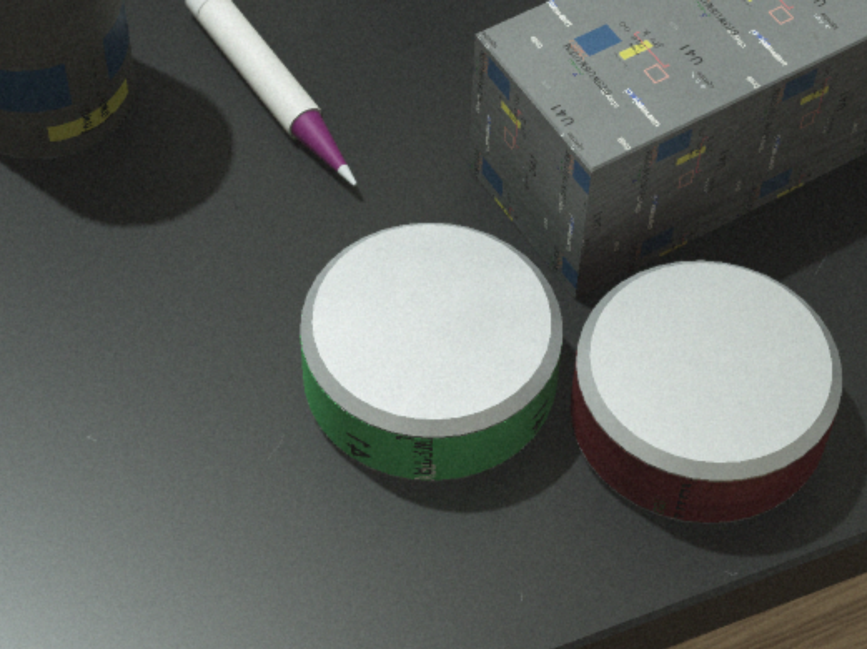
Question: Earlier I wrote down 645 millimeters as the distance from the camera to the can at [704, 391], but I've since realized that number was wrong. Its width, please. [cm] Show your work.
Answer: Depth ≈ 64.7 cm
Opposite edges: (577, 350), (828, 433)
Apparent span = √((828 - 577)² + (433 - 350)²) = 264 px
Focal length ≈ 2050 px
Actual span = depth × apparent span / focal length = 64.7 × 264 / 2050 = 8.3 cm
